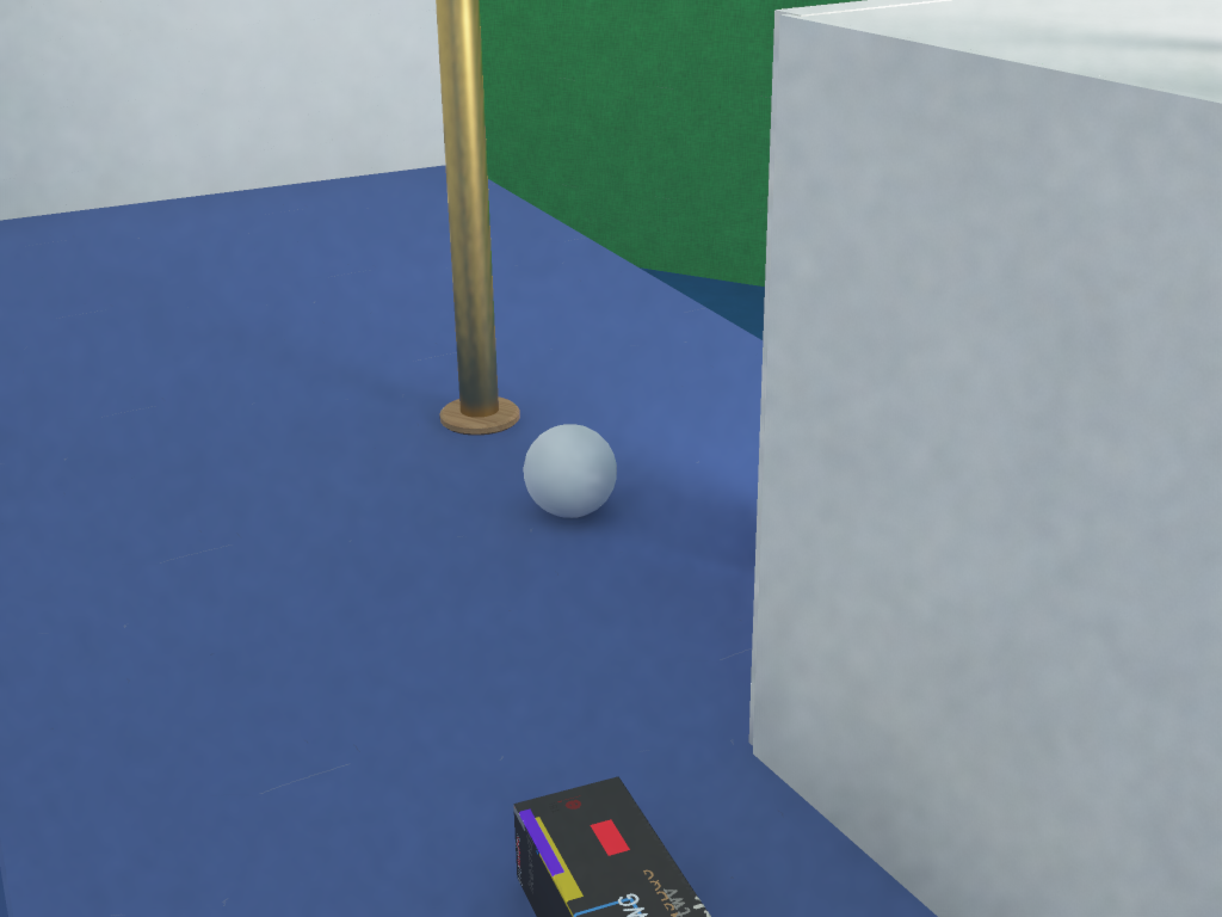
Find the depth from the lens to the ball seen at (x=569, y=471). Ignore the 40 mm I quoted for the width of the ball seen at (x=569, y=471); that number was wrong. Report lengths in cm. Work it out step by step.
Real span ~ 5.5 cm
Edge pixels: (524, 471), (616, 471)
Span in the image = 616 - 524 = 92 px
Focal length ~ 1450 px
Depth = focal length * real span / span in the image = 1450 * 5.5 / 92 = 86.7 cm
